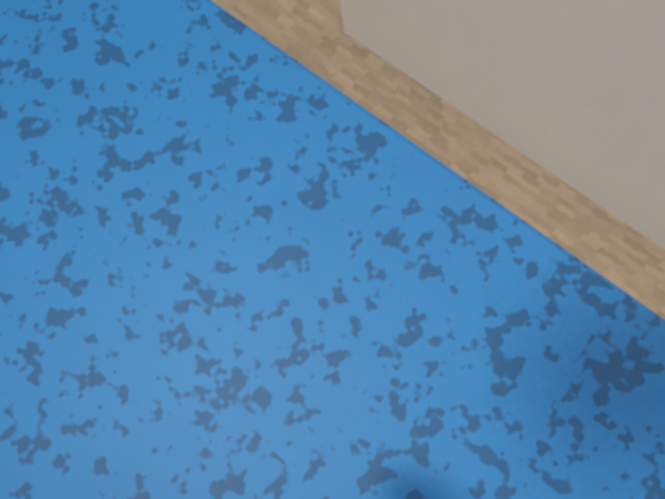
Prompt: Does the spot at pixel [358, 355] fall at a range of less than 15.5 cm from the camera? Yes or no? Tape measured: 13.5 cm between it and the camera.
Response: yes

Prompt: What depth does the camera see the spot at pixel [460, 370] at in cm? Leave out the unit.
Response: 13.2

